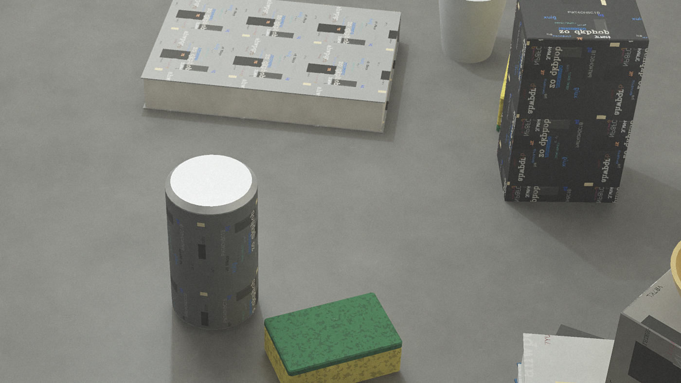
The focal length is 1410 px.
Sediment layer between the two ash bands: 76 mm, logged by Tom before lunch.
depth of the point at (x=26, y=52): 1335 mm
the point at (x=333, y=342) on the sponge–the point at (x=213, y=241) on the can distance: 113 mm
